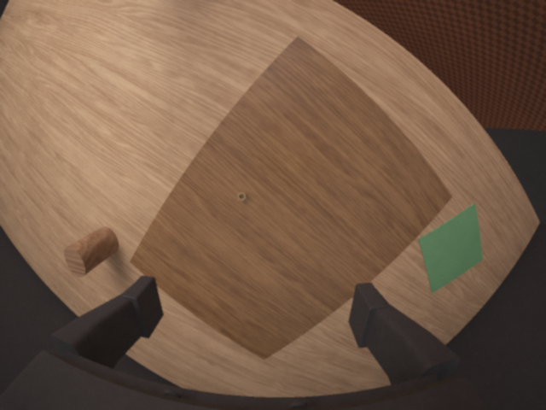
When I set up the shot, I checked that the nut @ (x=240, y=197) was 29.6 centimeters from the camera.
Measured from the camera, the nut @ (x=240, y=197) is 29.6 centimeters away.
